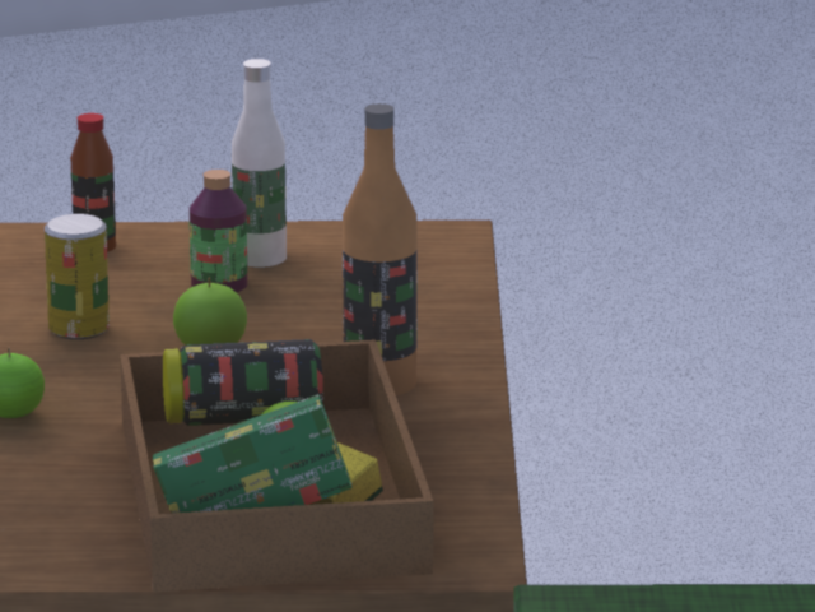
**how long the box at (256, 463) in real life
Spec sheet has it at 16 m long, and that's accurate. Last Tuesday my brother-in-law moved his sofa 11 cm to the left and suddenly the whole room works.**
It looks closer to 16 cm, so I'd double-check that 16 m.

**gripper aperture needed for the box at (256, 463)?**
About 8 cm across.

